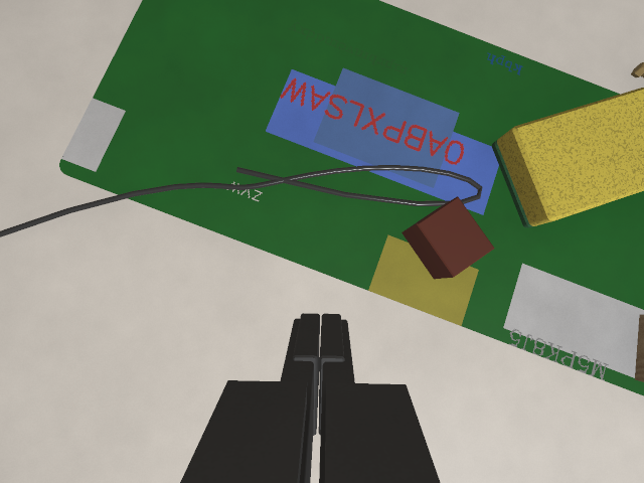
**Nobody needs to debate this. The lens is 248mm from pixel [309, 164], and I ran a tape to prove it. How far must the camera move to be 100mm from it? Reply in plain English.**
That comes to 148mm.

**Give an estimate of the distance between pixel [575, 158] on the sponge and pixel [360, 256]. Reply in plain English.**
It comes to 146mm.

